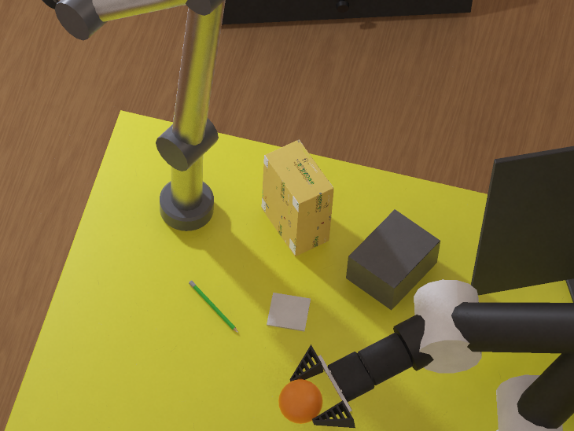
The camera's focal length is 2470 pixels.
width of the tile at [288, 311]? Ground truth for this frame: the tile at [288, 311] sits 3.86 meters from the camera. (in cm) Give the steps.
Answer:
Depth = 386.0 cm (your figure)
Opposite edges: (270, 308), (307, 315)
Span in the image = sqrt((307 - 270)**2 + (315 - 308)**2) = 38 px
Real span = depth * span in the image / focal length = 386.0 * 38 / 2470 = 5.9 cm
